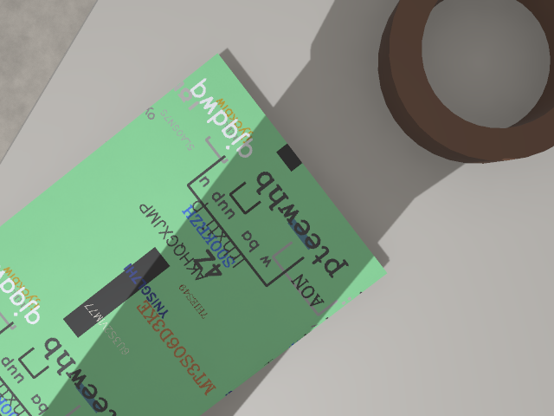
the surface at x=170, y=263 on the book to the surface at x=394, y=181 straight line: 5 inches
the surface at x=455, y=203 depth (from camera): 9.1 inches
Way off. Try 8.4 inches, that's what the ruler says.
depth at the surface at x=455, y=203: 8.4 inches
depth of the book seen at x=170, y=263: 8.1 inches
